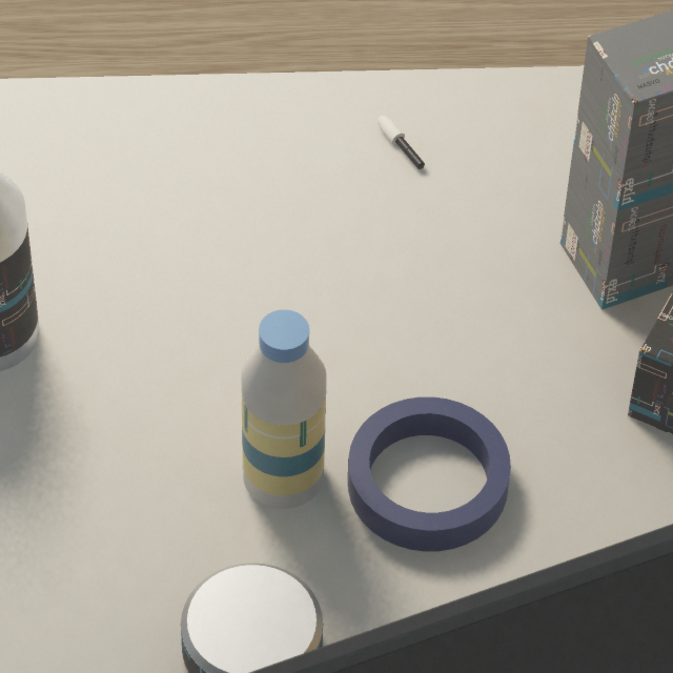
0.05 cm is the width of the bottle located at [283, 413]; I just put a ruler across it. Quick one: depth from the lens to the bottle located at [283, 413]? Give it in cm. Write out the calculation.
0.05 cm can't be right, so I'll go by the picture.
Real size ~ 5.0 cm
Edges: (242, 409), (325, 409)
Size in the image = 325 - 242 = 83 px
Focal length ~ 2640 px
Distance from the camera = focal length * real size / size in the image = 2640 * 5.0 / 83 = 159.0 cm
